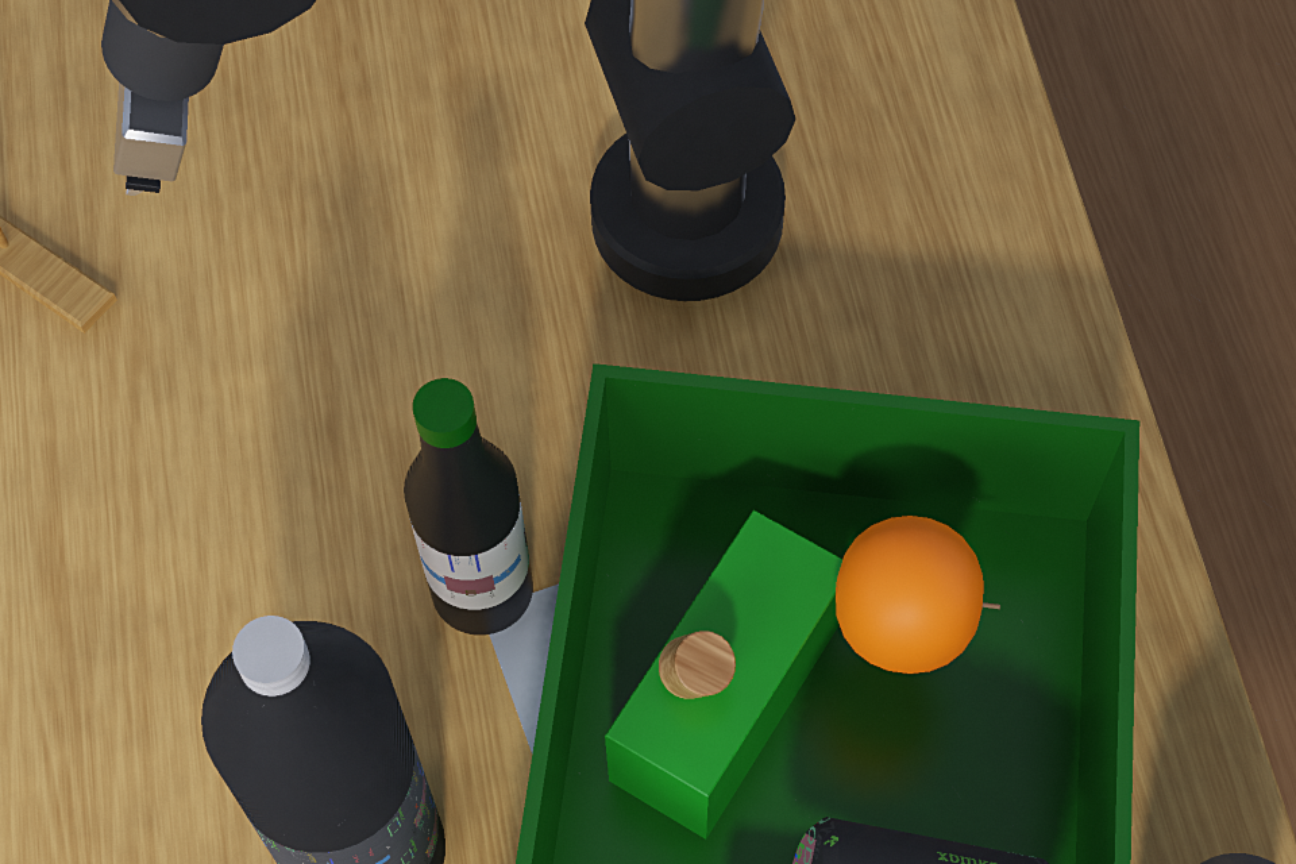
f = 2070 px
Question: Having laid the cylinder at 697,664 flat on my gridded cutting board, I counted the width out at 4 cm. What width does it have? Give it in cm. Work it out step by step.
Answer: Actual size ≈ 4.0 cm (as stated)
No estimate is needed, so the answer is 4.0 cm.
